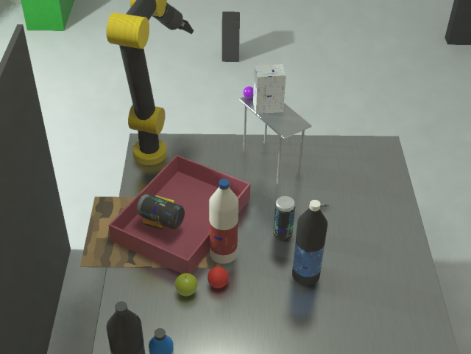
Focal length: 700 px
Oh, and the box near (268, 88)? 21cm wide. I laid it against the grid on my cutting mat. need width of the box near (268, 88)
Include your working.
Actual size = 21.0 cm (your figure)
No estimate is needed, so the answer is 21.0 cm.
